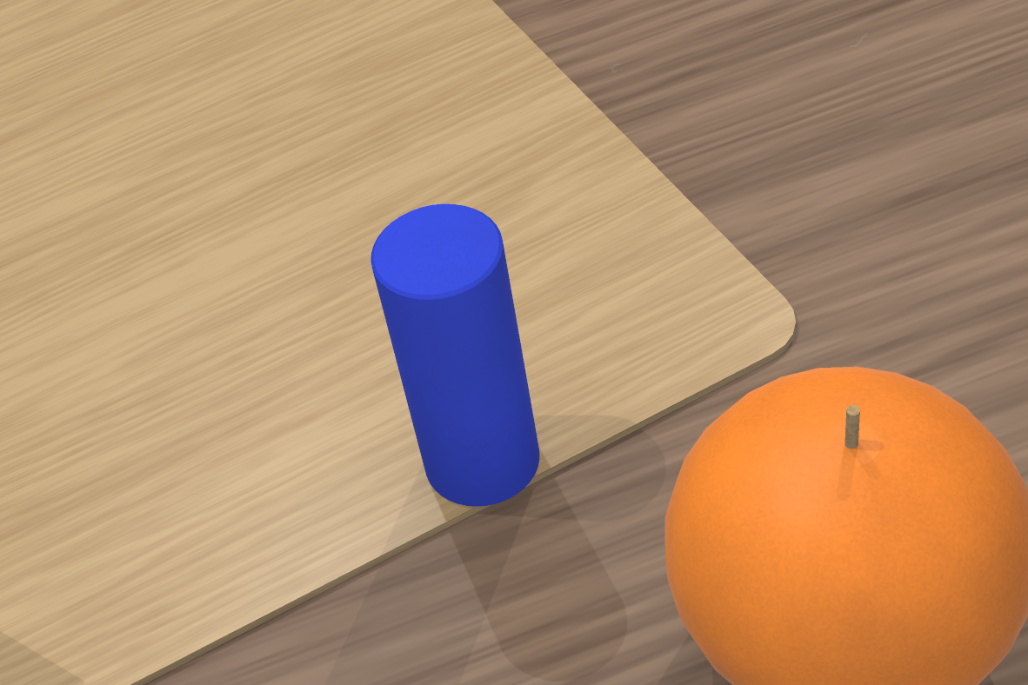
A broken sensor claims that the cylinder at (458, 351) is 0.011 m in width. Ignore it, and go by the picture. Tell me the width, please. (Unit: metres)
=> 0.028 m.
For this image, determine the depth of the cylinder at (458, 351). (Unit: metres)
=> 0.362 m.
